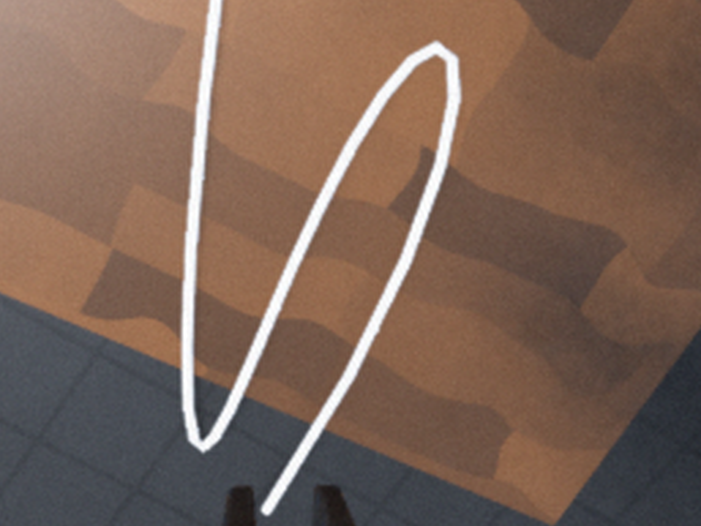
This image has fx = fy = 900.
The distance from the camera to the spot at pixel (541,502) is 46.1 cm.
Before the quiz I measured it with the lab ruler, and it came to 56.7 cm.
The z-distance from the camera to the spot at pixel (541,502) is 56.7 cm.
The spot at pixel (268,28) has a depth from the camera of 42.5 cm.
